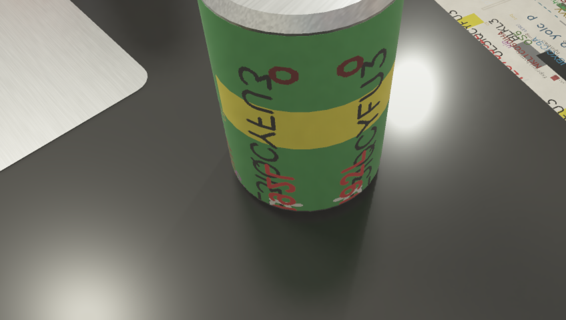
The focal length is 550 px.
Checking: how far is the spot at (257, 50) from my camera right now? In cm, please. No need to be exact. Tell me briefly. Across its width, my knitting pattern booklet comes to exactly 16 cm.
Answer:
The spot at (257, 50) sits about 18 cm away.
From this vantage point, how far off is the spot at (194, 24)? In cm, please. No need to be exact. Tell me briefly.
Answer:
The depth is 34 cm.
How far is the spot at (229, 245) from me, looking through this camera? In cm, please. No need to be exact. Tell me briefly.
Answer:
24 cm from the camera.
